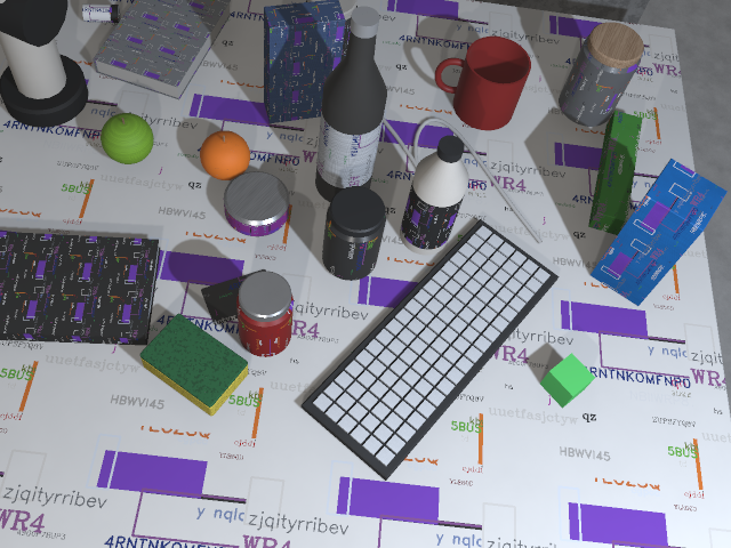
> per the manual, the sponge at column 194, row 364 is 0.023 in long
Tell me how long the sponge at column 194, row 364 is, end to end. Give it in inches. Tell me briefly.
That 0.023 in doesn't fit this picture. I'd estimate 4.3 in.
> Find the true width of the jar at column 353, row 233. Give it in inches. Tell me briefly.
2.6 in wide.
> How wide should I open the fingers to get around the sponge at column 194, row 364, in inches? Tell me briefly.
I'd estimate 2.9 in.
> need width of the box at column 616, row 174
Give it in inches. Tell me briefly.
Somewhere near 1.8 in.
